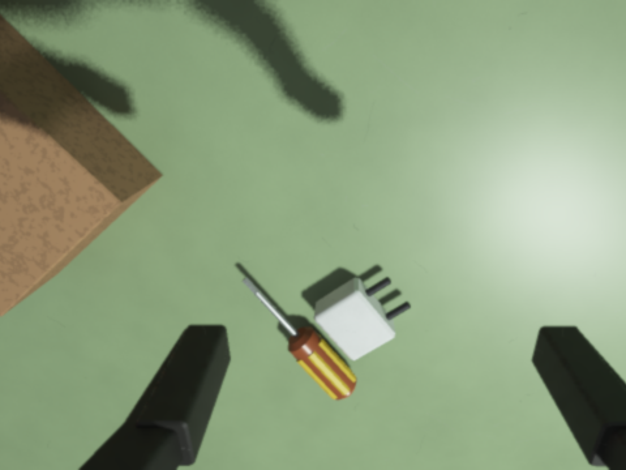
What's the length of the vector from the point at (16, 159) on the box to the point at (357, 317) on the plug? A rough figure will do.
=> About 0.17 metres
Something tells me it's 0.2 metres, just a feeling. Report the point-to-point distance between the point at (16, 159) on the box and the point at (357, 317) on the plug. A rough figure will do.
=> About 0.17 metres
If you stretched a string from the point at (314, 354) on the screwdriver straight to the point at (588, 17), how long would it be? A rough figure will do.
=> About 0.21 metres
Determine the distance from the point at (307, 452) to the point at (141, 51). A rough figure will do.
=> About 0.26 metres
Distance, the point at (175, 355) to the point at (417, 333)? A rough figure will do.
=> About 0.18 metres
